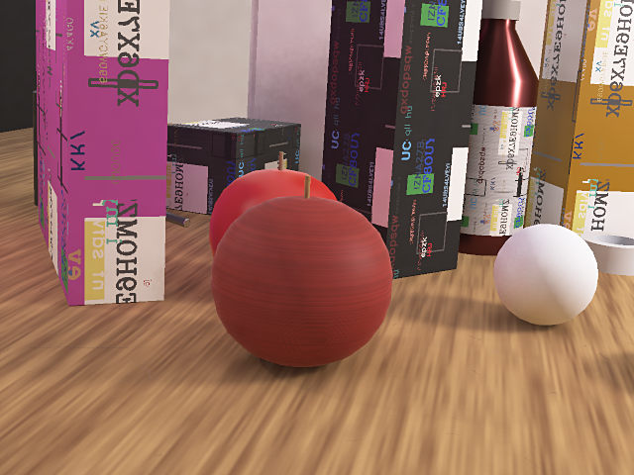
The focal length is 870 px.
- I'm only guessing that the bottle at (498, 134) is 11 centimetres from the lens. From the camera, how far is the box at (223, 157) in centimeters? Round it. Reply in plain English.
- The camera is 70 centimetres from the box at (223, 157).
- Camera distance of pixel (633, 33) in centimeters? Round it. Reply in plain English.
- Roughly 61 centimetres.
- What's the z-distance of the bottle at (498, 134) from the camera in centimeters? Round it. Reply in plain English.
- About 61 centimetres.
